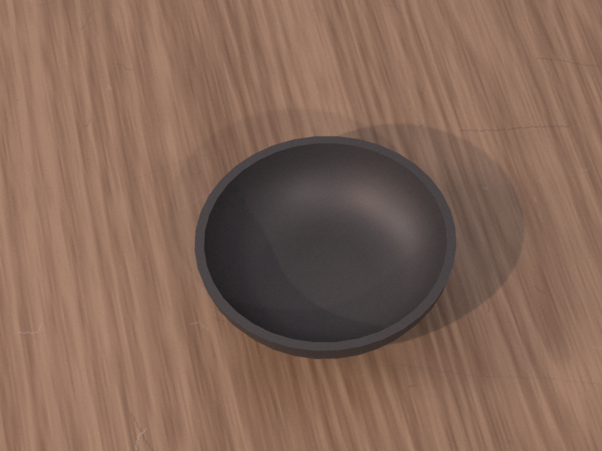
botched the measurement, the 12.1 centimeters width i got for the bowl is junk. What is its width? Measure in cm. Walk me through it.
Distance ≈ 56.4 cm
Edges: (194, 247), (455, 247)
Size in pixels = 455 - 194 = 261 px
Focal length ≈ 1790 px
Physical size = distance · size in pixels / focal length = 56.4 · 261 / 1790 = 8.2 cm
